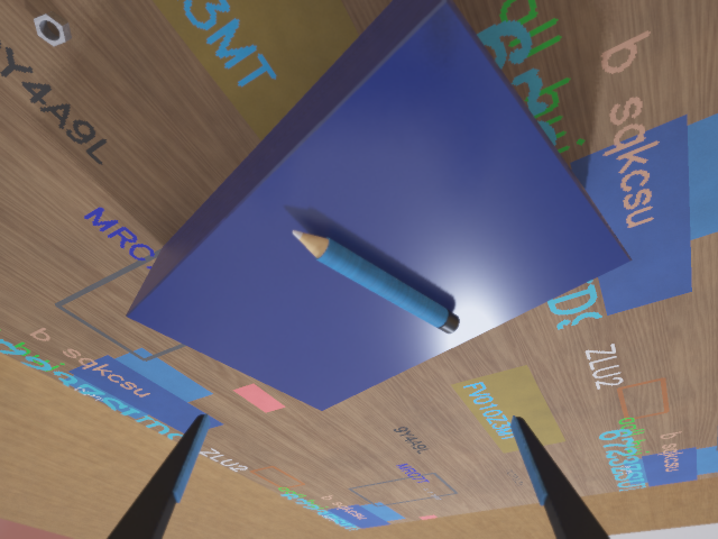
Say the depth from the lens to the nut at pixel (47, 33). Maybe 15.9 cm.
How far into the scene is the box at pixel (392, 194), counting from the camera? Approximately 14.9 cm.
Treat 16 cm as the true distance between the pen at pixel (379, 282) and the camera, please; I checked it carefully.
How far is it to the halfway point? It works out to 8 cm.
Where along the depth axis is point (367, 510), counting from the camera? 52.9 cm from the camera.
